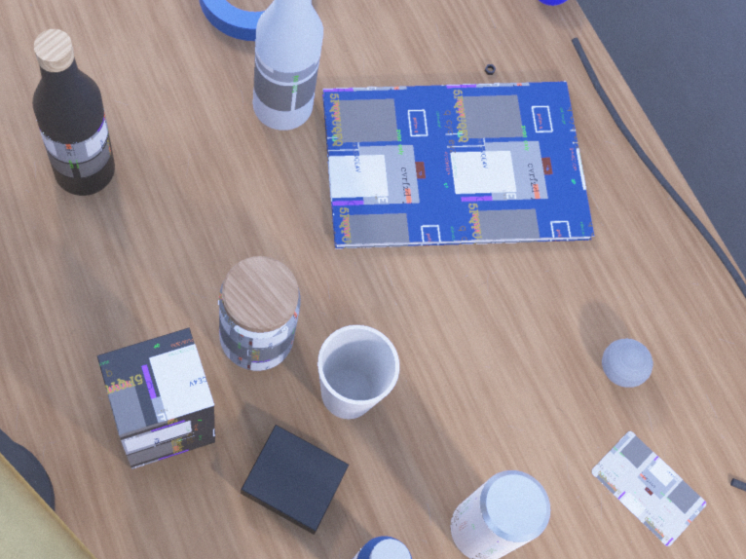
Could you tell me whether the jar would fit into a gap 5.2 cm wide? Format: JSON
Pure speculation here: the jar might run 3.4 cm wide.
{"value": false}

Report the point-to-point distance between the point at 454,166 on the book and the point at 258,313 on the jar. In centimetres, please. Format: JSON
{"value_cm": 29.2}

